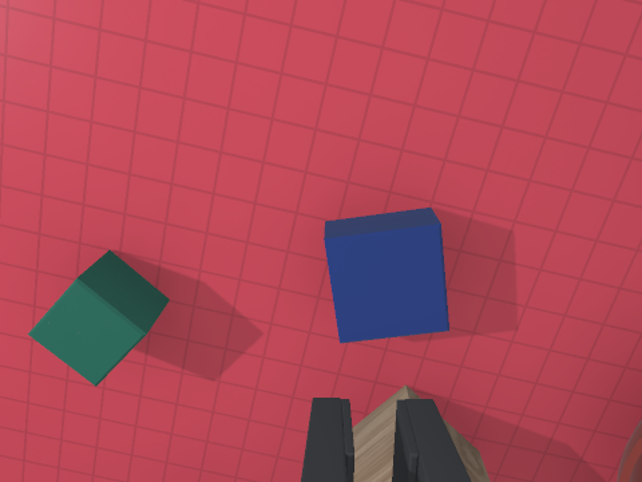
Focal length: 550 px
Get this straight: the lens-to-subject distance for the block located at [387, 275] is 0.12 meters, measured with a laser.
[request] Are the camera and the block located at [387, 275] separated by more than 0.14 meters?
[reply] Nope.
